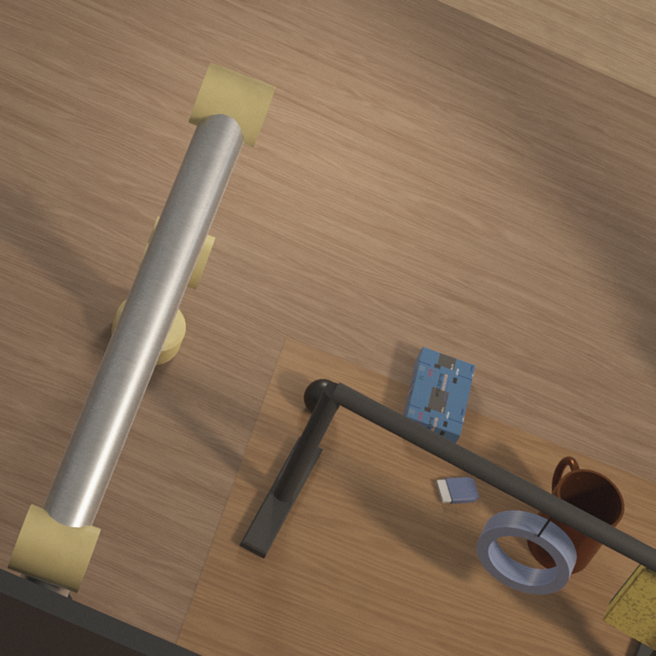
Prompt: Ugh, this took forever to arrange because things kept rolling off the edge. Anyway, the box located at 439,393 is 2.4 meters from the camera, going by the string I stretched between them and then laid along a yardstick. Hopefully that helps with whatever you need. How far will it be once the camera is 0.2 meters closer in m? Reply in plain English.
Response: It works out to 2.2 meters.

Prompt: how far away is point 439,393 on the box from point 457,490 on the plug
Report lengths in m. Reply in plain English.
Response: Straight-line distance, point 457,490 on the plug to point 439,393 on the box: 0.11 meters.

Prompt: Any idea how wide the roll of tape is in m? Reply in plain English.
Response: The width of the roll of tape is 0.1 meters.

